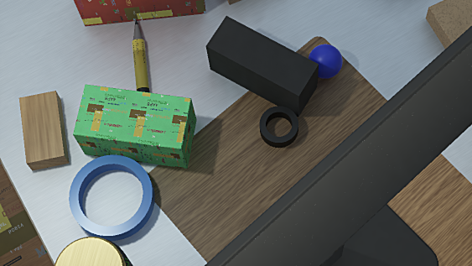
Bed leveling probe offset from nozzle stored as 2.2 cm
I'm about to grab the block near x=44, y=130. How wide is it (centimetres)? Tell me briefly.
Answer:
About 4.9 cm.
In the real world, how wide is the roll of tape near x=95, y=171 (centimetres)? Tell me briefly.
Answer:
Probably around 9.7 cm.
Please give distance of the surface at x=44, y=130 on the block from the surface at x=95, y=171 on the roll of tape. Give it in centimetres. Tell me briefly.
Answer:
~8 cm
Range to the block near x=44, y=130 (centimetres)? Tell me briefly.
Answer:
Around 118.4 cm.
